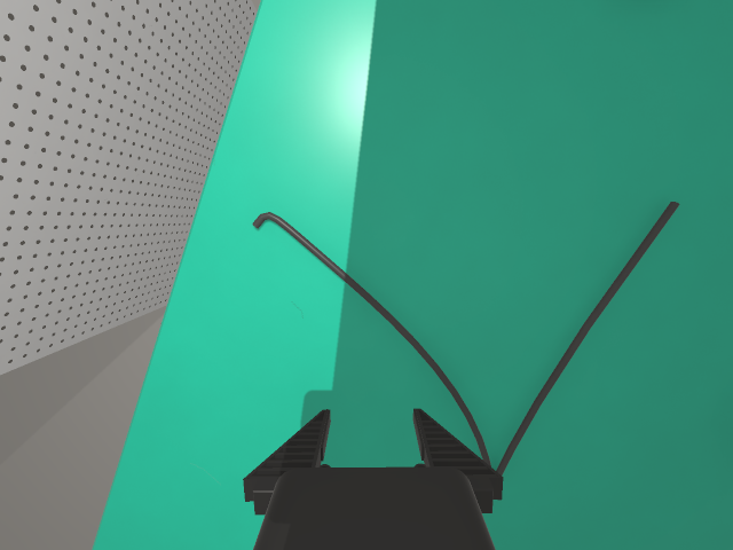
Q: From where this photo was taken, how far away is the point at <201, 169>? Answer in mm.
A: Approximately 819 mm
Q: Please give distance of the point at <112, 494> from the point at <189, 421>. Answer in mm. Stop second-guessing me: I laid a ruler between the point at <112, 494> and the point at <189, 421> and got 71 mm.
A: 71 mm
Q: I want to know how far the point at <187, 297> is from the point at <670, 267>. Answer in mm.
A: Approximately 259 mm
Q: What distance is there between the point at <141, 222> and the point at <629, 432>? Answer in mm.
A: Approximately 808 mm
